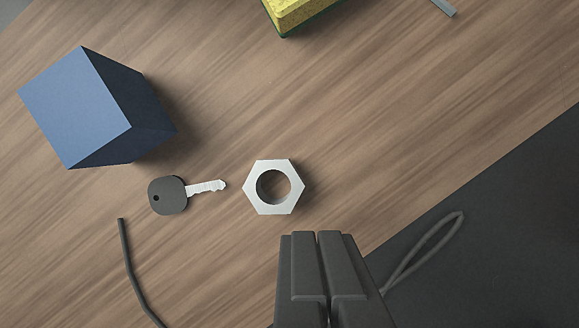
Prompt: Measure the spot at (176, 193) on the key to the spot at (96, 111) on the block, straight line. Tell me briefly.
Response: I get 6.4 cm.

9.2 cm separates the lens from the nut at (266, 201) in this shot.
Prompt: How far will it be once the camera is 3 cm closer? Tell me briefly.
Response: It works out to 6.2 cm.

